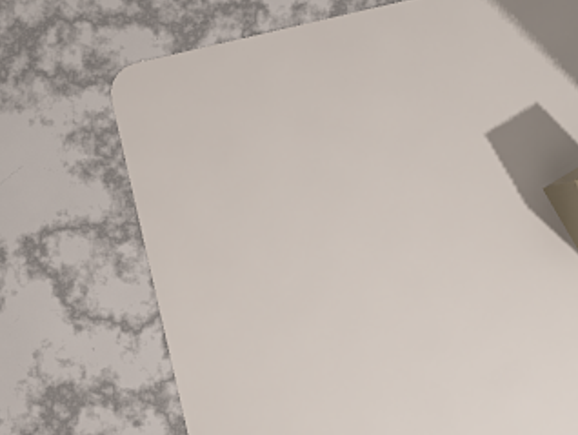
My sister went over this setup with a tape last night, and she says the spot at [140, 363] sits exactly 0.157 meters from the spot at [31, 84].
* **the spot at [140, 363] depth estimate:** 0.329 meters.
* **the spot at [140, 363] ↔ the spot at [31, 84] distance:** 0.157 meters.
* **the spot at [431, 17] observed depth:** 0.365 meters.
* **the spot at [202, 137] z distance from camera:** 0.344 meters.
